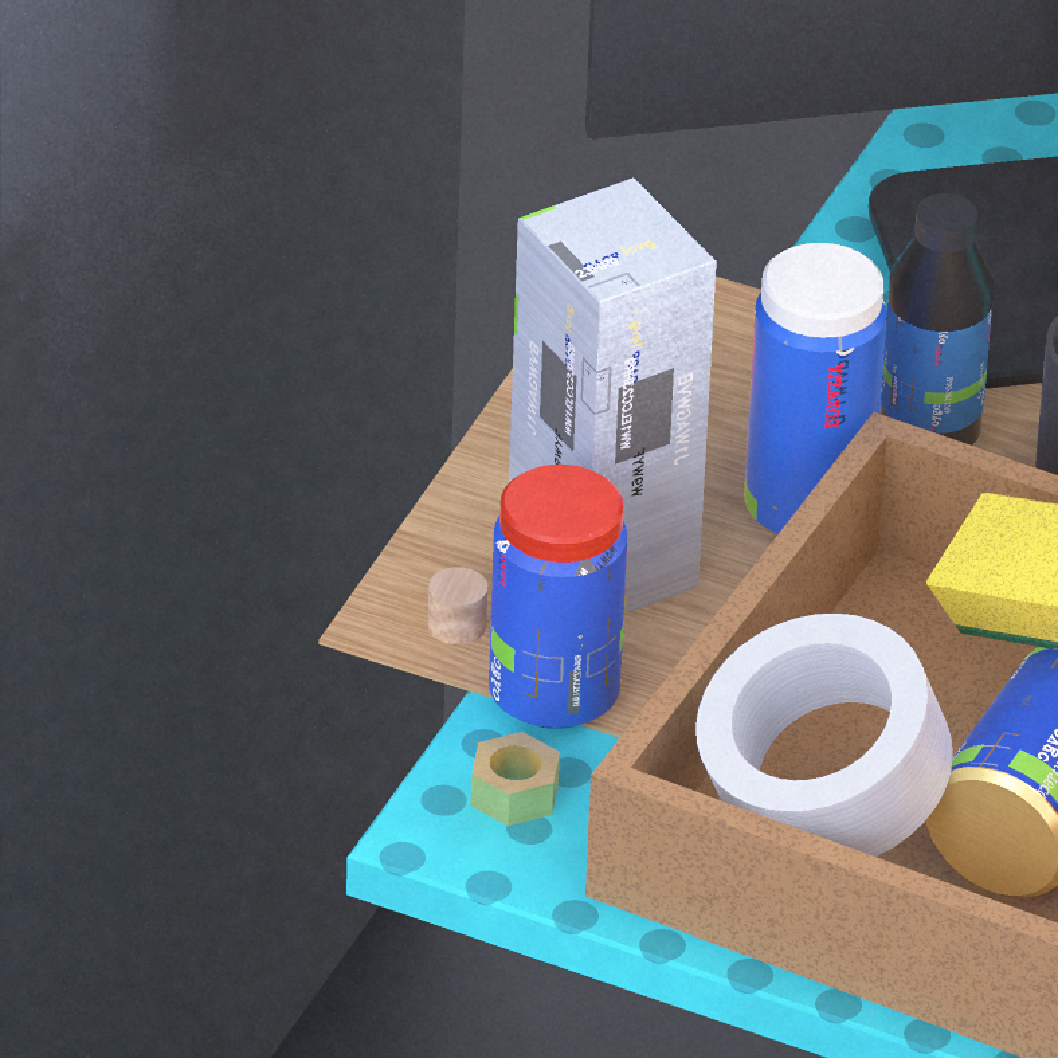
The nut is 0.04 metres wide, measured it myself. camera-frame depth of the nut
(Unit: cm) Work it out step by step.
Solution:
Actual span ~ 4.0 cm, as given
Edges: (471, 776), (557, 781)
Apparent span = sqrt((557 - 471)**2 + (781 - 776)**2) = 86 px
Focal length ~ 8410 px
Distance from the camera = focal length * actual span / apparent span = 8410 * 4.0 / 86 = 391.2 cm
